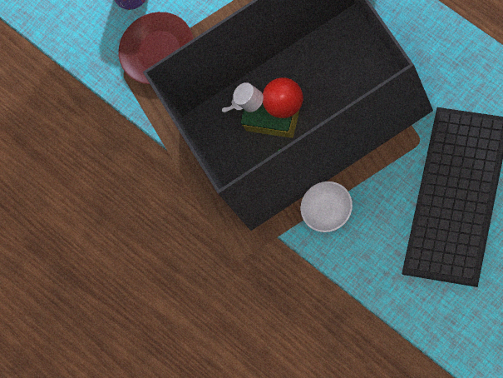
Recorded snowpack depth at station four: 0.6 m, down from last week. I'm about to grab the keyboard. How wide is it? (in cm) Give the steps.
Distance ≈ 292.1 cm
Opposite edges: (420, 189), (493, 203)
Size in pixels = √((493 - 420)² + (203 - 189)²) = 74 px
Focal length ≈ 1720 px
Actual size = distance × size in pixels / focal length = 292.1 × 74 / 1720 = 12.6 cm
